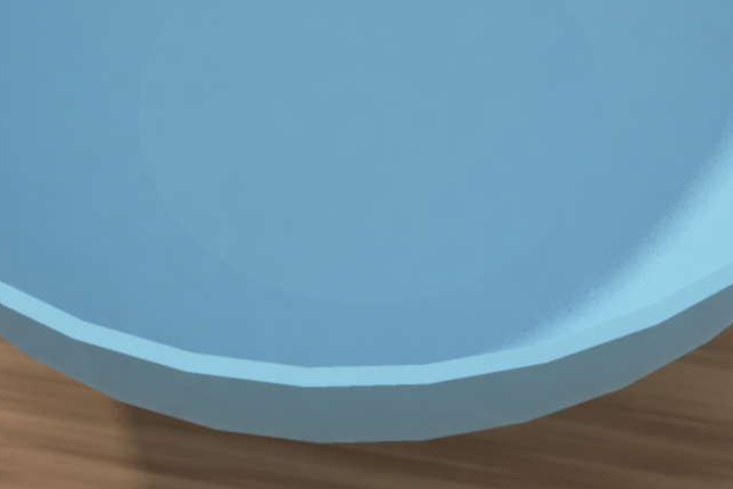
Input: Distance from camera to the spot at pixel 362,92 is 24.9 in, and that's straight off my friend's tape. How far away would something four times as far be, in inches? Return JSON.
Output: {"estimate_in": 99.6}
